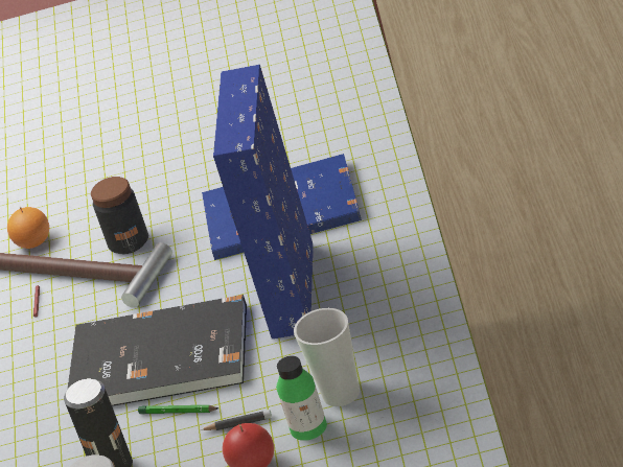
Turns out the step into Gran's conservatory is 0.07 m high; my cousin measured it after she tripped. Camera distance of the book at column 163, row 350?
3.03 m
